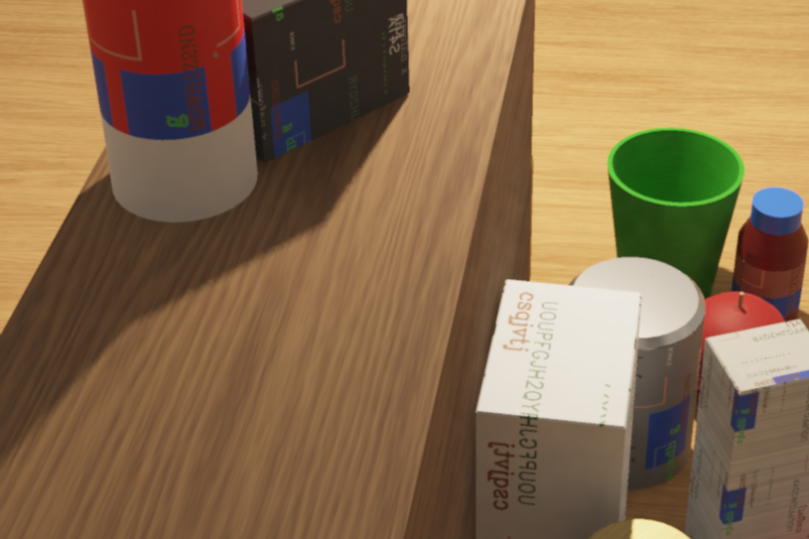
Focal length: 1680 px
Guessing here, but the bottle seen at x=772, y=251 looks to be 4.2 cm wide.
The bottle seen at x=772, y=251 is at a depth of 98.3 cm.
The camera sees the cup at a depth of 105 cm.
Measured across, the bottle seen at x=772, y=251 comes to 4.1 cm.
